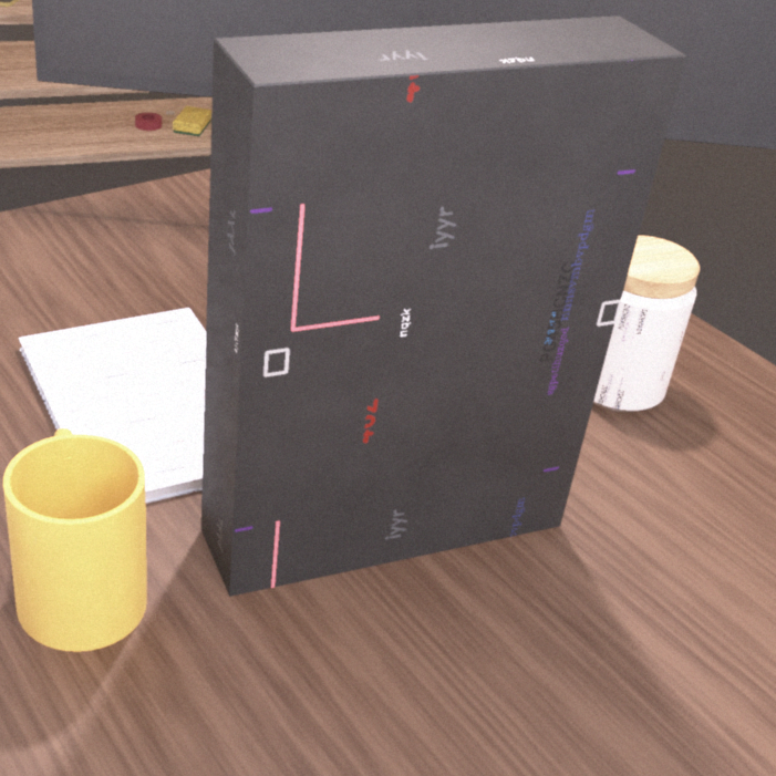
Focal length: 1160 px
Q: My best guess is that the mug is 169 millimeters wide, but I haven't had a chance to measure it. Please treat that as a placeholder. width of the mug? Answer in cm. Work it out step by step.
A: Depth: about 57.0 cm
Opposite edges: (8, 539), (145, 538)
Size in the image = sqrt((145 - 8)^2 + (539 - 538)^2) = 137 px
True size = depth * size in the image / focal length = 57.0 * 137 / 1160 = 6.7 cm
